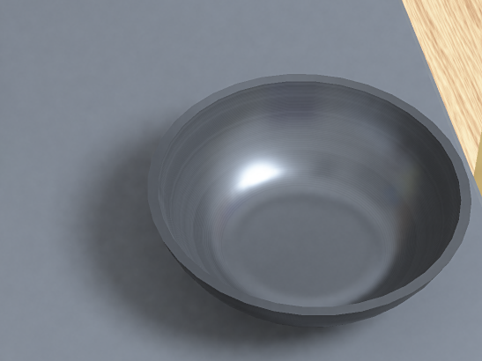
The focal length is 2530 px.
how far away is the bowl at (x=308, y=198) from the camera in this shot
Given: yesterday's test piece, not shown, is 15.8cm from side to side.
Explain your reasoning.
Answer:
Physical size ≈ 9.2 cm
Opposite edges: (148, 200), (470, 200)
Size in the image = 470 − 148 = 322 px
Distance = focal length × physical size / size in the image = 2530 × 9.2 / 322 = 72.3 cm
